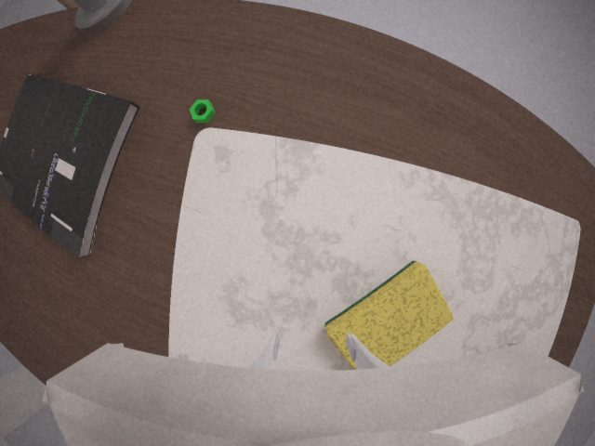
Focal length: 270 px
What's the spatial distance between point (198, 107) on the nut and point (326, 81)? 120 millimetres
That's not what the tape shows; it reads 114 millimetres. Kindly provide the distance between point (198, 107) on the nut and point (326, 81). 114 millimetres
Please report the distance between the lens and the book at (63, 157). 204 millimetres
